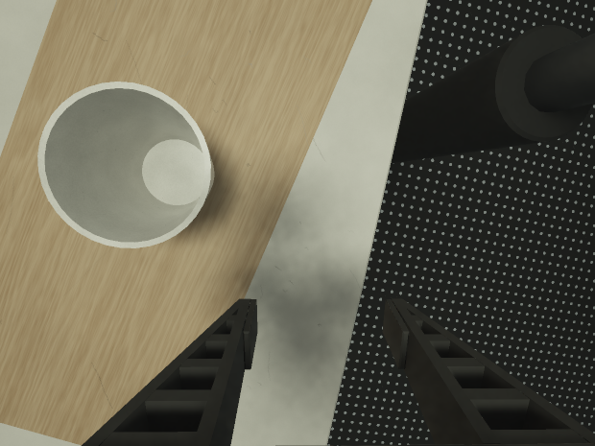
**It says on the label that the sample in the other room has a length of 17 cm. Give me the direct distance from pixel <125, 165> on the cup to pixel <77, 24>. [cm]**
11.2

